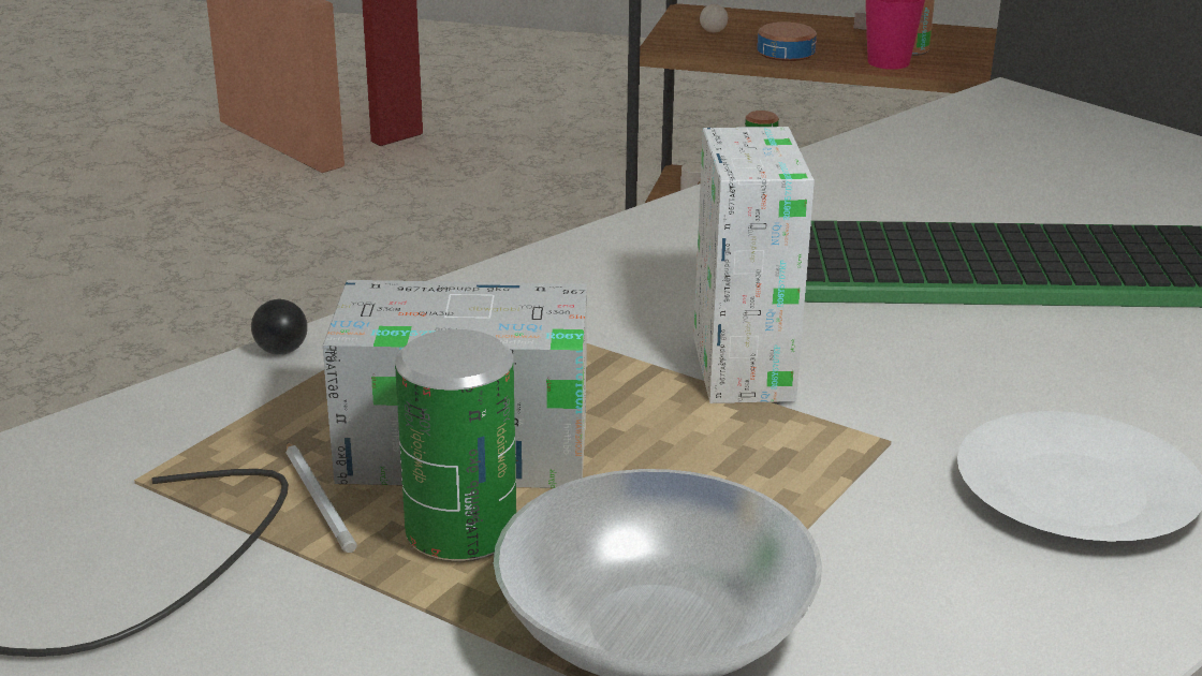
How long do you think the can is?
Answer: approximately 5.2 inches
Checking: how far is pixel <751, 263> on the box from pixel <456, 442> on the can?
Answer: approximately 10.3 inches
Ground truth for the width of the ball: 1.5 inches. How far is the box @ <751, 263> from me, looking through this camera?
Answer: approximately 40.4 inches
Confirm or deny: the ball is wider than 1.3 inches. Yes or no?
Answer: yes
